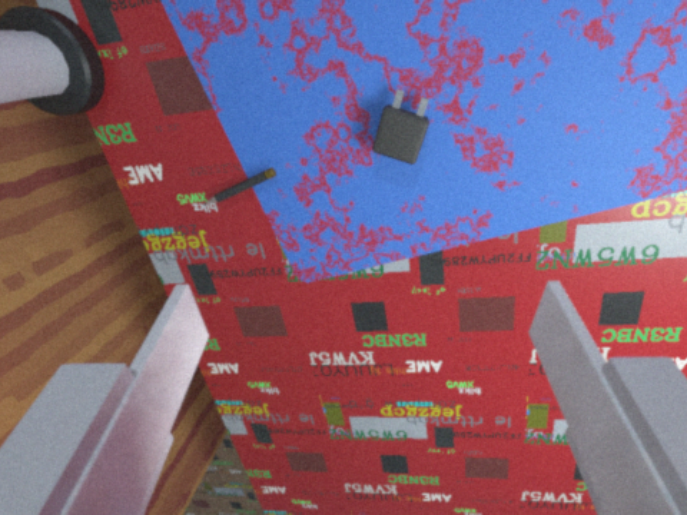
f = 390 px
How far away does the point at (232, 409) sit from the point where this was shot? 593mm
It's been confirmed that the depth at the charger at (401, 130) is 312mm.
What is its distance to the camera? 312mm
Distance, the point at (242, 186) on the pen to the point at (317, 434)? 361mm
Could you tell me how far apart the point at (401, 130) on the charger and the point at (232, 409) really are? 446mm
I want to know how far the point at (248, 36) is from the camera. 325mm
